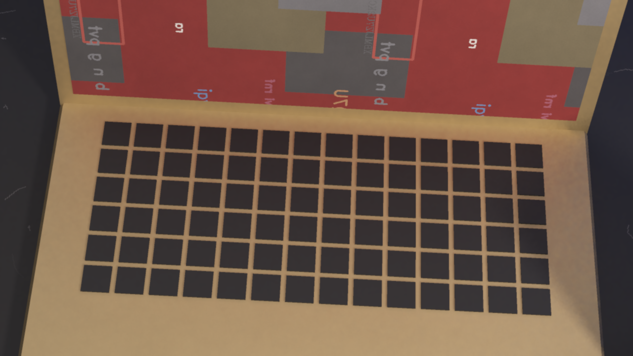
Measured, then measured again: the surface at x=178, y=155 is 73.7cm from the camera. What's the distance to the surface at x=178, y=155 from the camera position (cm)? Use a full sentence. Along the camera's viewing axis, the surface at x=178, y=155 is 73.7cm out.
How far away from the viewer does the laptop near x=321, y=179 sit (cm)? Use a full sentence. The distance from the camera to the laptop near x=321, y=179 is 73.4cm.
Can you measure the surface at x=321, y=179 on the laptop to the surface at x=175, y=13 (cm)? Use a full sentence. The segment joining the surface at x=321, y=179 on the laptop and the surface at x=175, y=13 has a length of 13cm.
